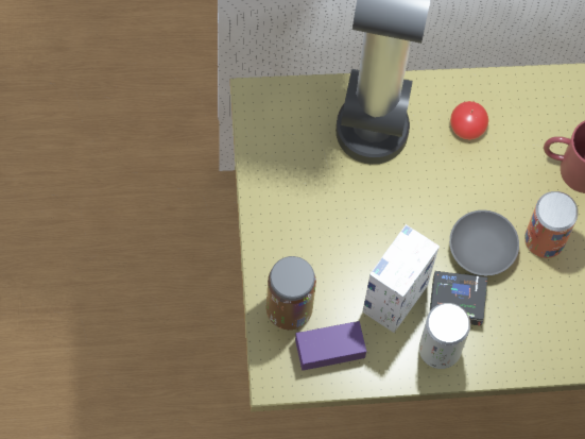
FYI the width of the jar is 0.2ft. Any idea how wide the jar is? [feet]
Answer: 0.2
